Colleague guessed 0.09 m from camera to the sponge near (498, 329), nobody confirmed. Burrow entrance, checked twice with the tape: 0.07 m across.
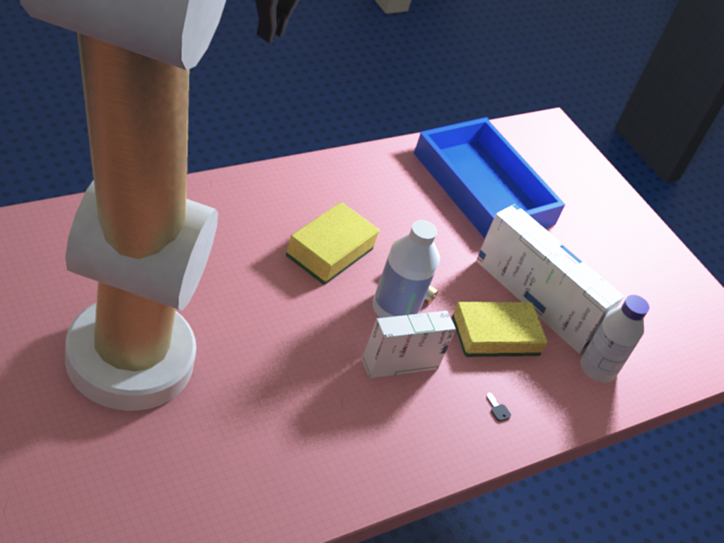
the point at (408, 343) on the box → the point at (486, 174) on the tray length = 0.42 m
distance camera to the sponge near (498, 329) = 1.31 m
